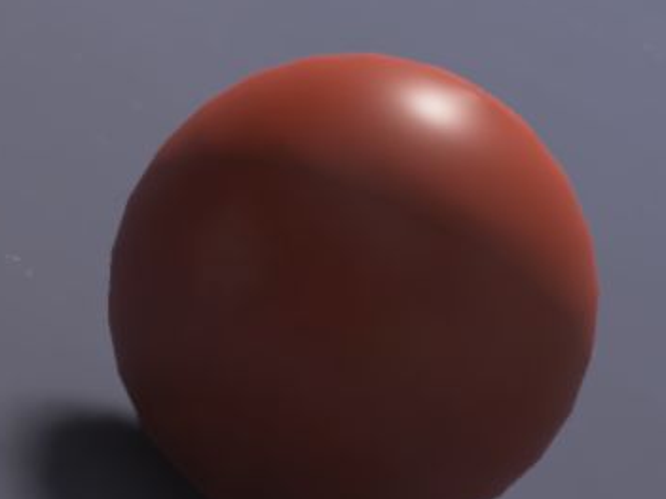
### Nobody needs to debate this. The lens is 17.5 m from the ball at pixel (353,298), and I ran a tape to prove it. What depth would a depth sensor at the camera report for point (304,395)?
Point (304,395) sits about 17.6 inches away.

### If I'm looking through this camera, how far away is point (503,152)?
18 inches.

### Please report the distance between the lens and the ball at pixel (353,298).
It looks closer to 17.5 inches, so I'd double-check that 17.5 m.

